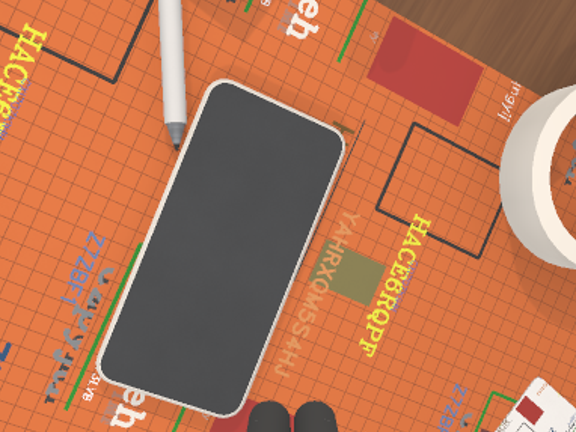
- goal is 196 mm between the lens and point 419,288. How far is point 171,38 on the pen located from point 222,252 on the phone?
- 93 mm
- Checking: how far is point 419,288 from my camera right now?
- 260 mm
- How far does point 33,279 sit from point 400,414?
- 183 mm
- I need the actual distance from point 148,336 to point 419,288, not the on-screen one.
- 131 mm
